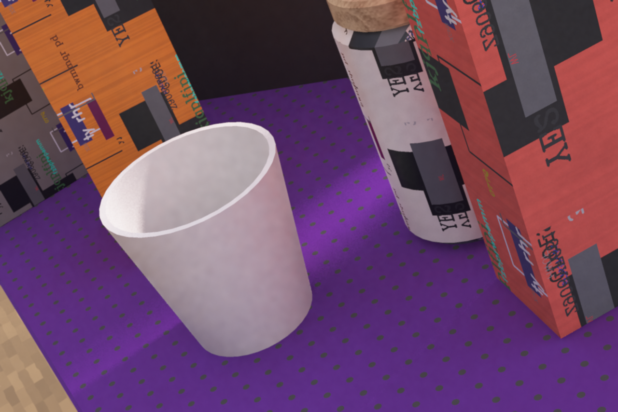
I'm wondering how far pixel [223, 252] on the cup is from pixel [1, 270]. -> about 243 millimeters
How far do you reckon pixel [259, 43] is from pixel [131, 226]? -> about 235 millimeters
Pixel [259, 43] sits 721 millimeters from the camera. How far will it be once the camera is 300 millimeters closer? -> 421 millimeters
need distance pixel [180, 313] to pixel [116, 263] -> about 123 millimeters
